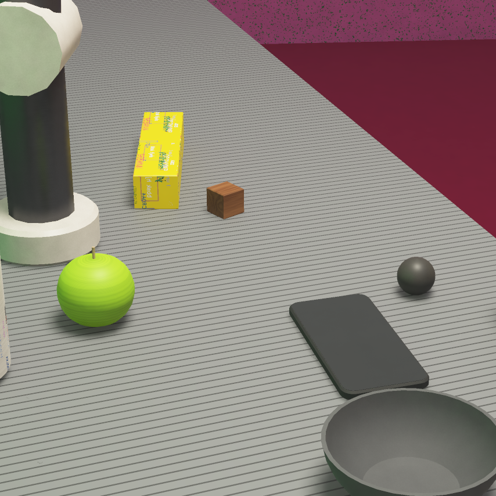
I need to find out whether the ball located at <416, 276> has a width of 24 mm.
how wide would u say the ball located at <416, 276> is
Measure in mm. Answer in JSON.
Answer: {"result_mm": 33}
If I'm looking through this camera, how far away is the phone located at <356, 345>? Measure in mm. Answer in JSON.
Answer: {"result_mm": 976}
